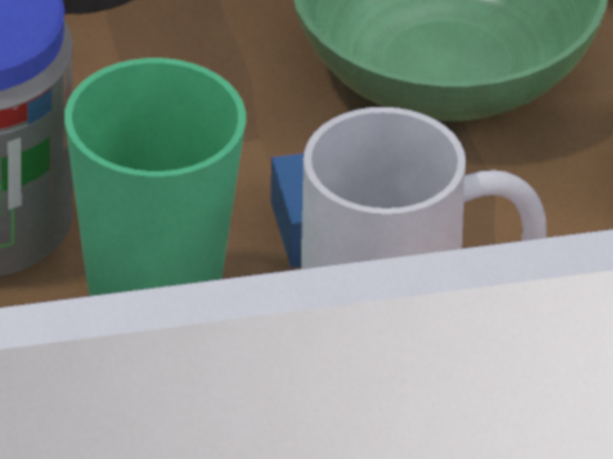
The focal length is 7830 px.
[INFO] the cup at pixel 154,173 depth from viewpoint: 321 cm
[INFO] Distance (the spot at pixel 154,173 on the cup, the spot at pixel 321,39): 19 cm
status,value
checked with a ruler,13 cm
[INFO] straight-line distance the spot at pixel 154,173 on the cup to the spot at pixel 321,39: 13 cm
